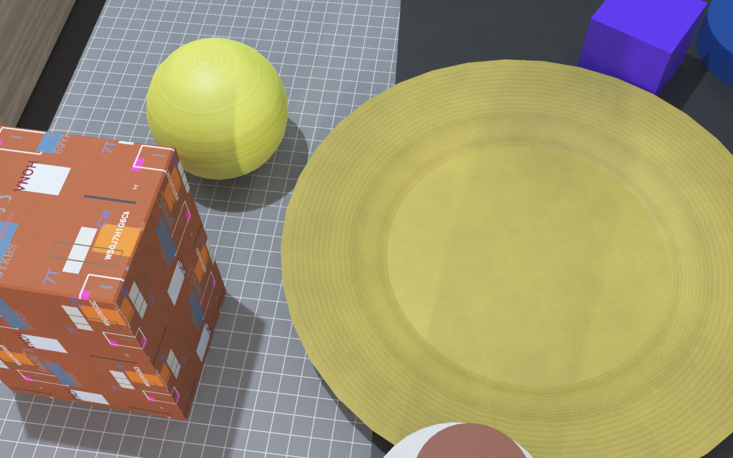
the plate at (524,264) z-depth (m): 0.37
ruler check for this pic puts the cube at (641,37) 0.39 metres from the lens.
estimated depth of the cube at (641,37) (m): 0.39
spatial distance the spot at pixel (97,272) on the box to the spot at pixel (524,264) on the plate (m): 0.19
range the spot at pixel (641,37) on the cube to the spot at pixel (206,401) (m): 0.27
